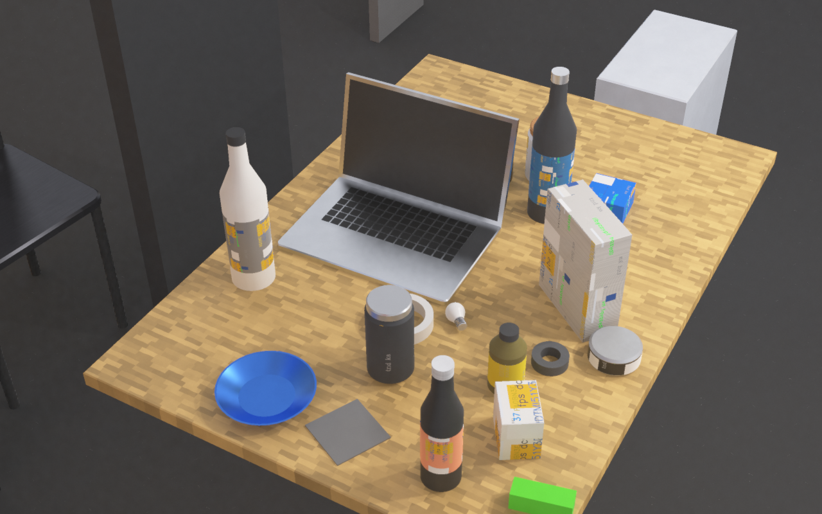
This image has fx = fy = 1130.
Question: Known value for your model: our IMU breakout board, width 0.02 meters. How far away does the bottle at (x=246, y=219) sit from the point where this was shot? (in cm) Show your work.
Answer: True size ≈ 7.4 cm
Opposite edges: (222, 211), (267, 206)
Apparent size = sqrt((267 - 222)^2 + (211 - 206)^2) = 45 px
Distance = focal length * true size / apparent size = 1130 * 7.4 / 45 = 185.8 cm
